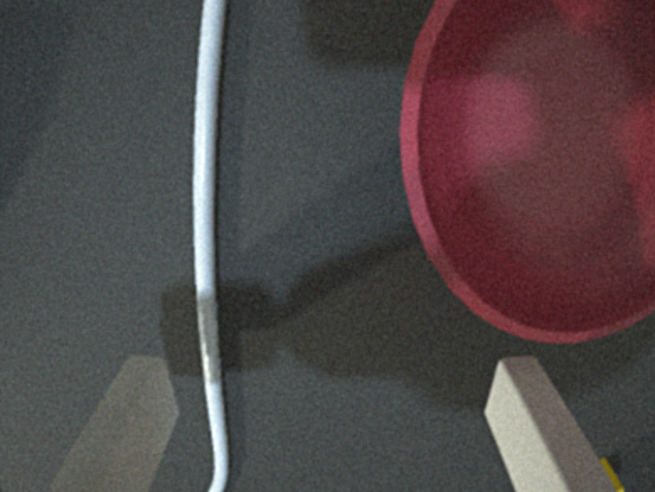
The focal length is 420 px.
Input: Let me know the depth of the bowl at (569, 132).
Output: 9.4 centimetres
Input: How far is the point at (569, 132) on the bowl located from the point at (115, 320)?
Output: 14.2 centimetres
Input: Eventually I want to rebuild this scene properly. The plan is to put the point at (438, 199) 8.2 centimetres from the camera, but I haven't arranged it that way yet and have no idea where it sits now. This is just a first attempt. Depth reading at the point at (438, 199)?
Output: 8.7 centimetres
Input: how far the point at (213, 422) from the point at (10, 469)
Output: 14.4 centimetres
